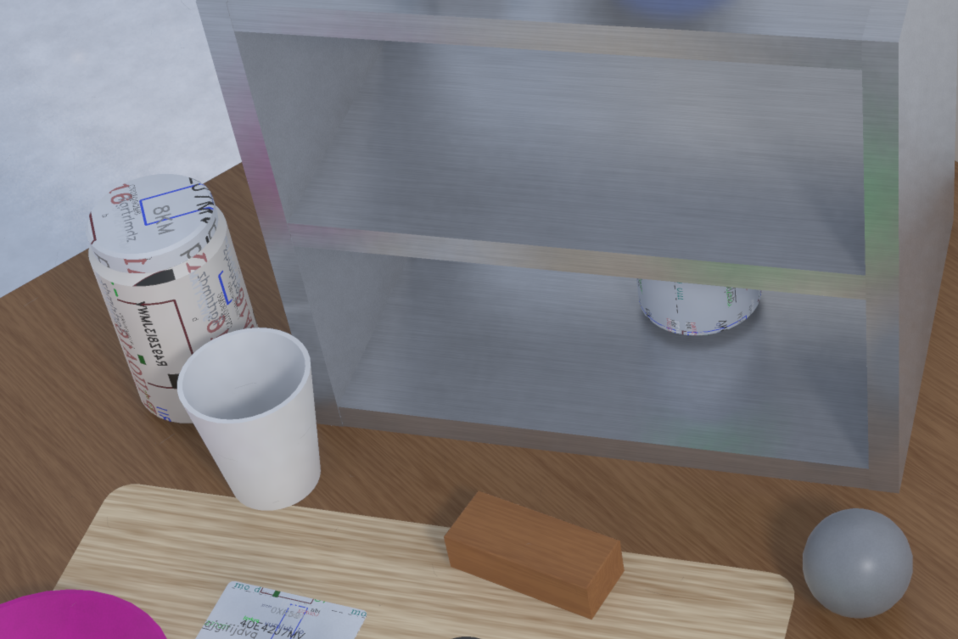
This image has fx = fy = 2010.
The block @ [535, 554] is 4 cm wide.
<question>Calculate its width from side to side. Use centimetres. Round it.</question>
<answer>4 cm.</answer>
